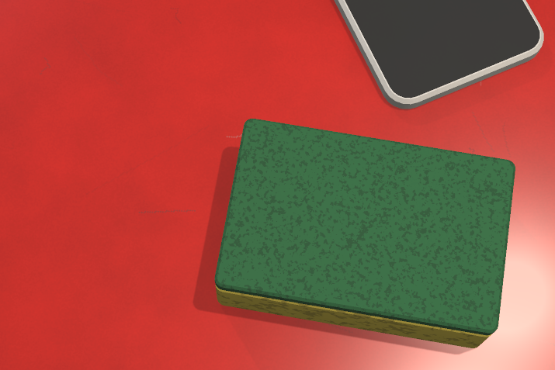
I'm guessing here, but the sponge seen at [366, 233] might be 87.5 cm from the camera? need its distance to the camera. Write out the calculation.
Actual size ~ 10.1 cm
Edges: (227, 211), (505, 256)
Size in the image = sqrt((505 - 227)**2 + (256 - 211)**2) = 282 px
Focal length ~ 1060 px
Depth = focal length * actual size / size in the image = 1060 * 10.1 / 282 = 38.0 cm
